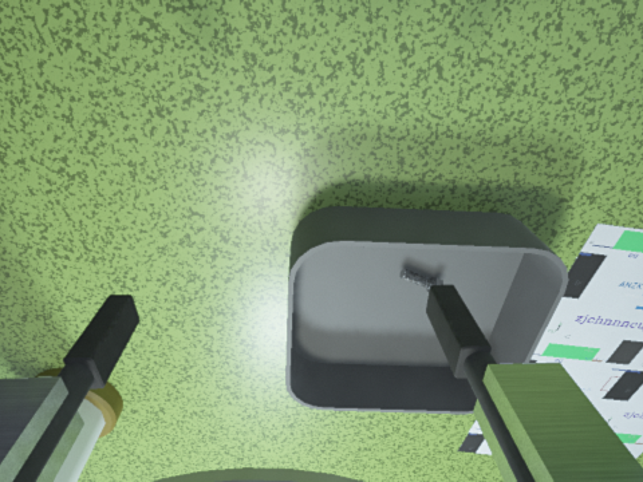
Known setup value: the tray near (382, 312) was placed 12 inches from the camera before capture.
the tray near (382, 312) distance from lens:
12 inches.
